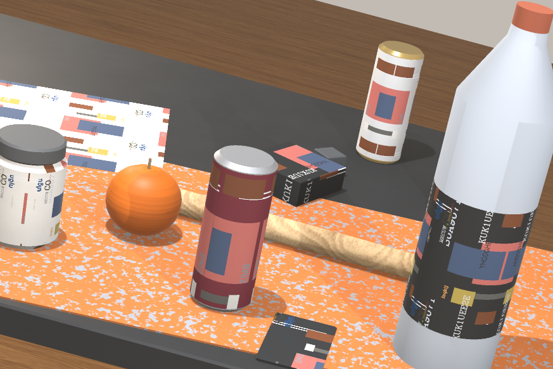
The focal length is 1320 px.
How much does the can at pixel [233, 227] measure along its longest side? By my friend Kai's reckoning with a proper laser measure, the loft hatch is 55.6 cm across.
Around 14.1 cm

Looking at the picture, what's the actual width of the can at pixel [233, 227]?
Around 5.2 cm

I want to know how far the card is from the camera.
Around 109.3 cm

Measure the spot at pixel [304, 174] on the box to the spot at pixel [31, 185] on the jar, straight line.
Around 32.9 cm

